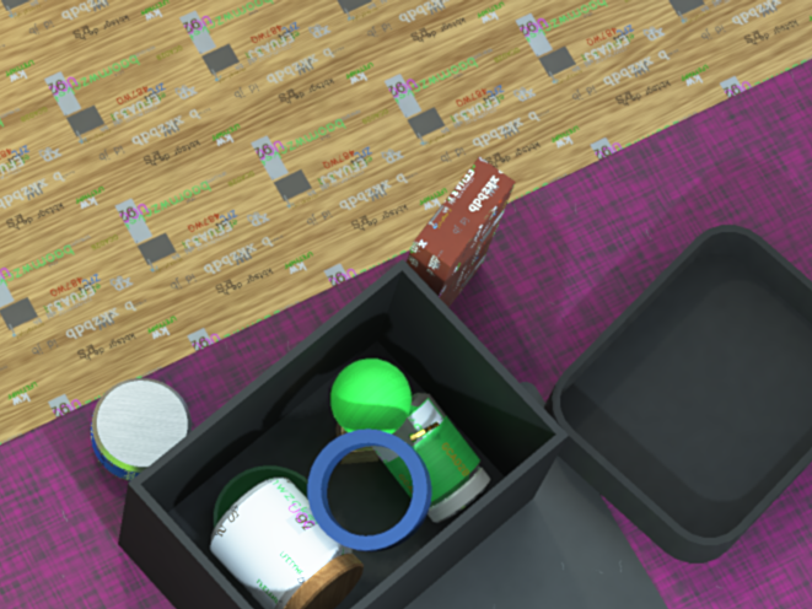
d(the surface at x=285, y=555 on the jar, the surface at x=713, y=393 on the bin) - 45 centimeters
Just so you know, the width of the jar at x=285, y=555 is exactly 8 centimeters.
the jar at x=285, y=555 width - 8 centimeters
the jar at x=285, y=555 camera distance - 272 centimeters
